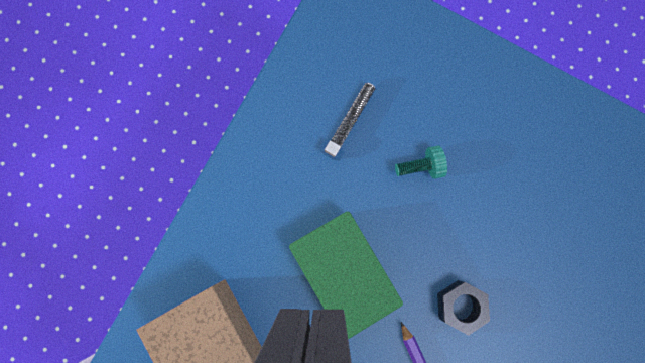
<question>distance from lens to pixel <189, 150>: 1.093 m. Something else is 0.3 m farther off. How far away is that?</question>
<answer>1.393 m</answer>
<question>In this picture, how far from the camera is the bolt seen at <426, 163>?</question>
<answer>0.435 m</answer>
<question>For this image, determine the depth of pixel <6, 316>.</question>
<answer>1.037 m</answer>
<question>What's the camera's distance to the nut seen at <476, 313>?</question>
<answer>0.429 m</answer>
